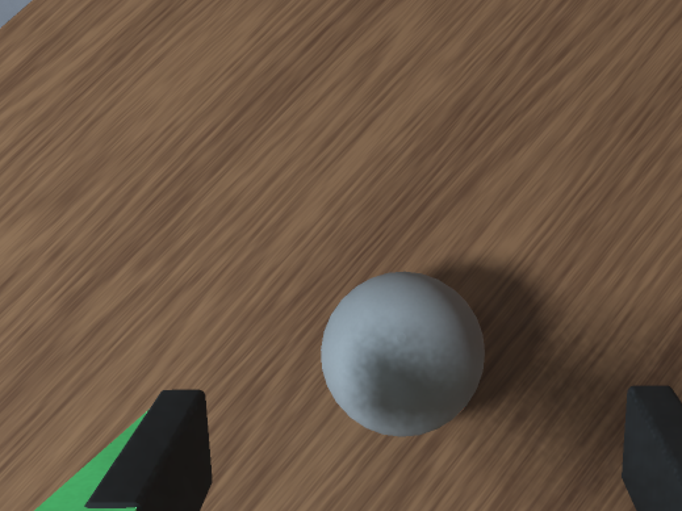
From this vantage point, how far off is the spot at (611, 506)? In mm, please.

203mm.

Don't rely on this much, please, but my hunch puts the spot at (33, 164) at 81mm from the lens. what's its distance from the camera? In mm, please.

246mm.

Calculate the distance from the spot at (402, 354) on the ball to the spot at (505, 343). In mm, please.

49mm.

